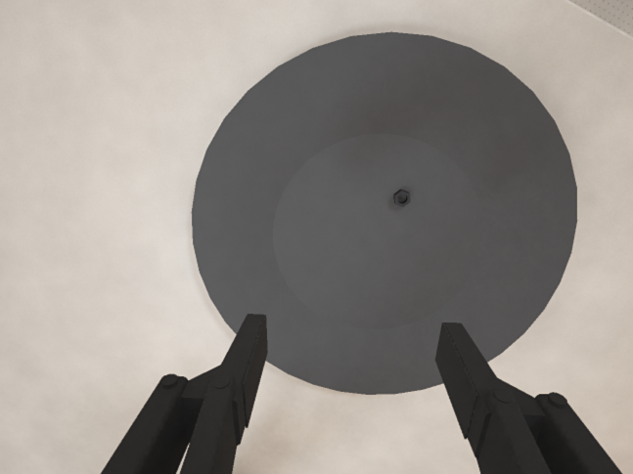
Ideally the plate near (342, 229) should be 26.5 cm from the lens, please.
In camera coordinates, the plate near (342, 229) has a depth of 24.4 cm.
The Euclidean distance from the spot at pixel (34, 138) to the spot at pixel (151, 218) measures 8.9 cm.
